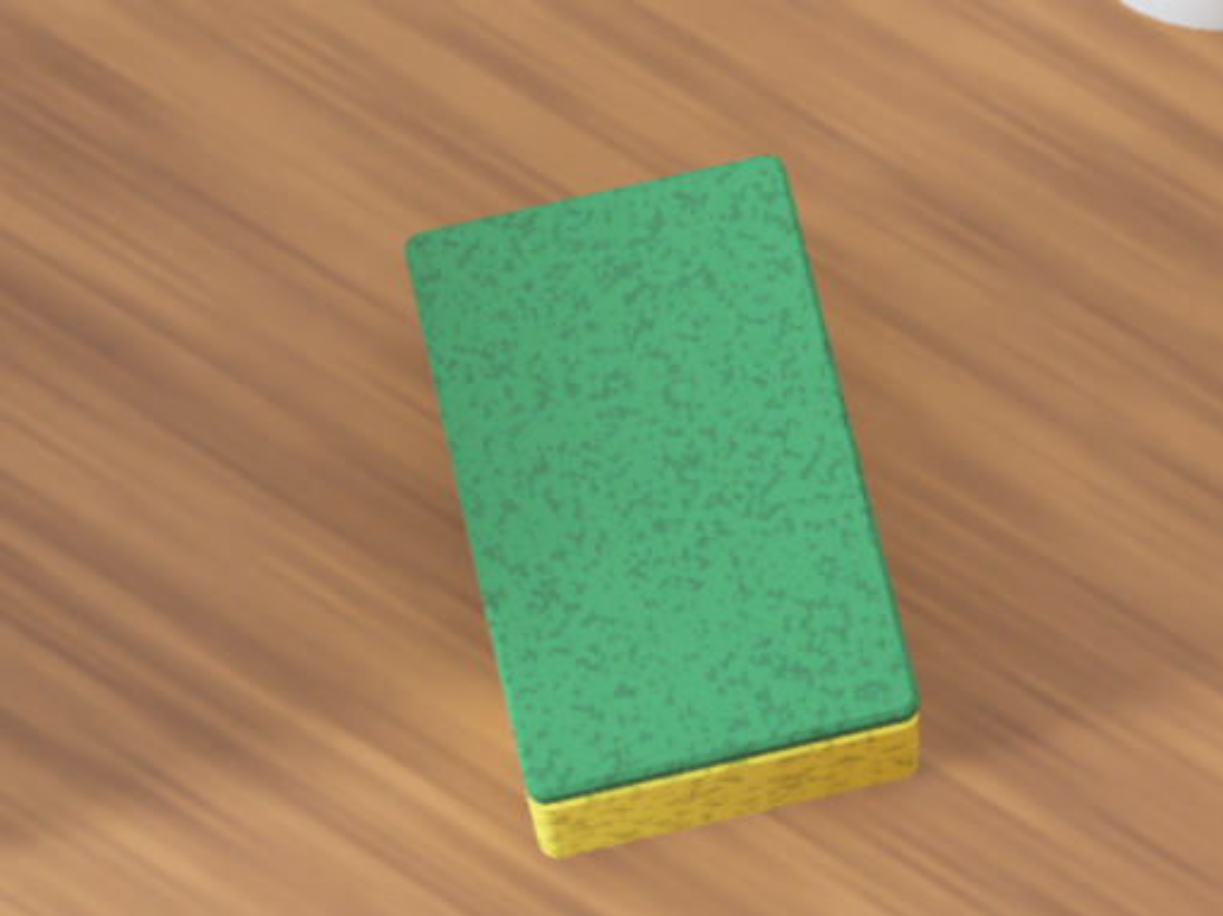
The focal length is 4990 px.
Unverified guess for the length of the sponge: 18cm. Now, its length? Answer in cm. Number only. 9.6
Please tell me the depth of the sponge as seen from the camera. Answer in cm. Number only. 74.1
